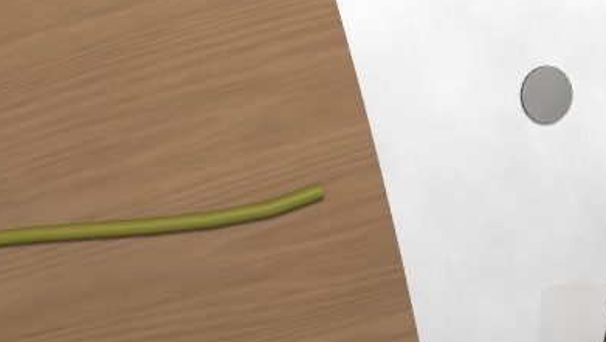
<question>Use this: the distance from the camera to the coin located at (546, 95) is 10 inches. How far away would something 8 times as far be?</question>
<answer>80 inches.</answer>
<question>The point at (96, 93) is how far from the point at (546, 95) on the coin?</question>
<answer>7 inches.</answer>
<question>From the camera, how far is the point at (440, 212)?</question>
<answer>10.3 inches.</answer>
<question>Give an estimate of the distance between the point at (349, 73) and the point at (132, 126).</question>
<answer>3.3 inches.</answer>
